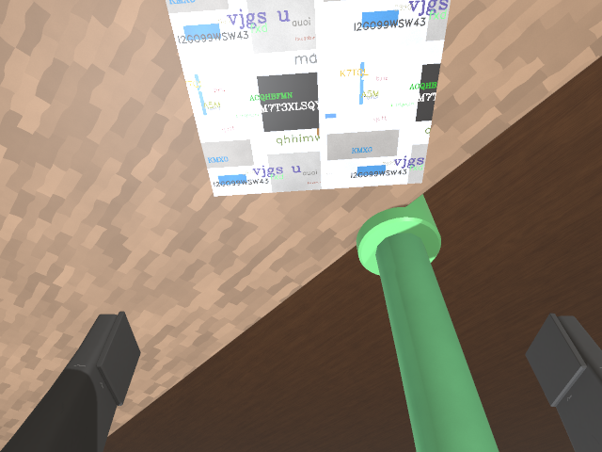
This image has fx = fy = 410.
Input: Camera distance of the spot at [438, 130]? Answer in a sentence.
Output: The spot at [438, 130] is at a depth of 37.4 cm.
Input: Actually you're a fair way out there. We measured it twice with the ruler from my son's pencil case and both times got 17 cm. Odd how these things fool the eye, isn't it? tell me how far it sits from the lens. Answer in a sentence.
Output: Measured from the camera, the spot at [438, 130] is 17 cm away.
